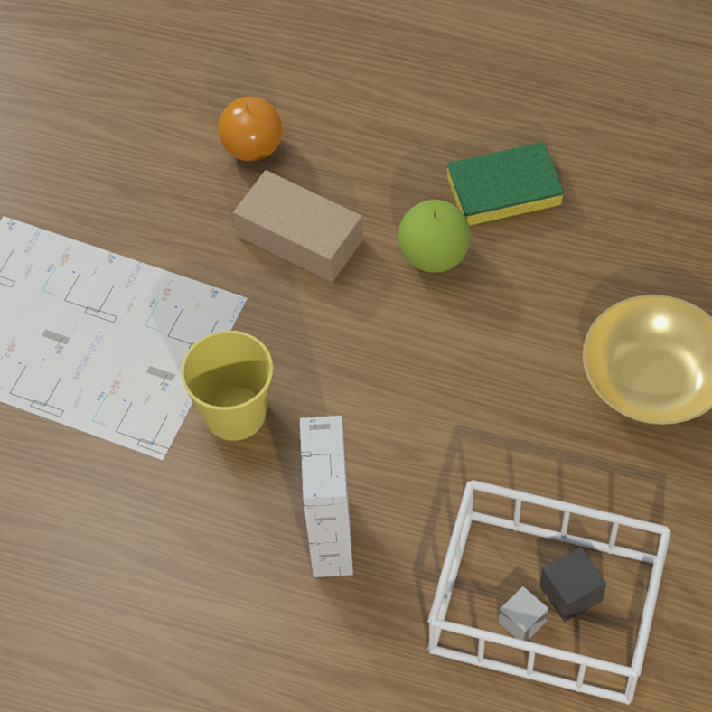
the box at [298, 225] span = 0.4 ft.
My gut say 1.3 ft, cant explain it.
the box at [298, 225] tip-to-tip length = 0.4 ft.
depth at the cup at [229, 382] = 6 ft.
